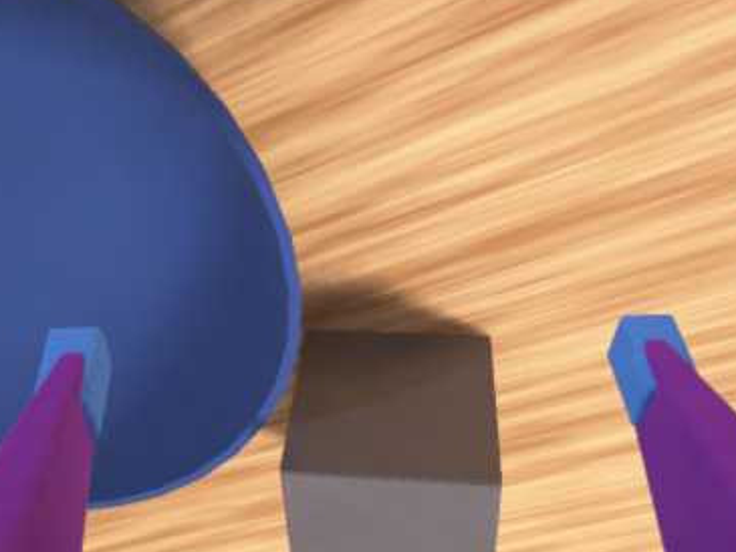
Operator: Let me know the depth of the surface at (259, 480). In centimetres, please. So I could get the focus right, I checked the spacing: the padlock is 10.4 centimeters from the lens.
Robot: 30.5 centimetres.
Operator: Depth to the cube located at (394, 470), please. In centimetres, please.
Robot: 21.6 centimetres.
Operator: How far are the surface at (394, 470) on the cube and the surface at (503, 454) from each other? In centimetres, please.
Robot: 8 centimetres.
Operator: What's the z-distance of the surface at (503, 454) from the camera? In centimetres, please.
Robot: 28.7 centimetres.
